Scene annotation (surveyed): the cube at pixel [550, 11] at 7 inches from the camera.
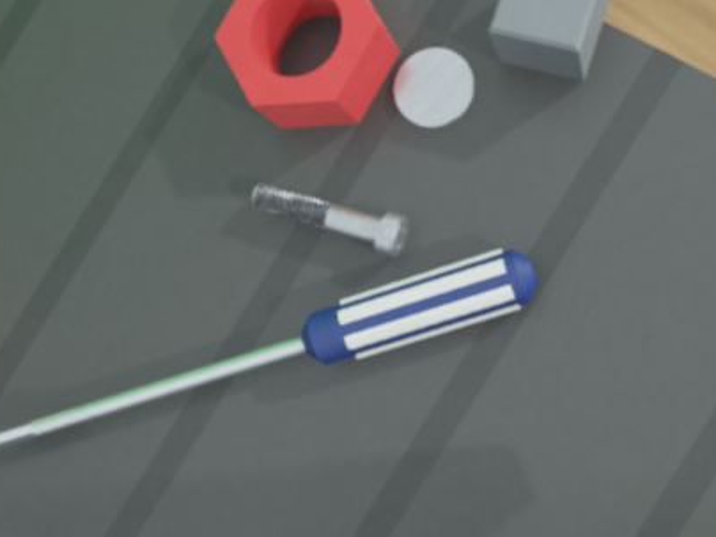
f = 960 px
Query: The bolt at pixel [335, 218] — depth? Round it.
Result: The camera is 8 inches from the bolt at pixel [335, 218].
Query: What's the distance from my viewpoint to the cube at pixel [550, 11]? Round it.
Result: The camera is 7 inches from the cube at pixel [550, 11].
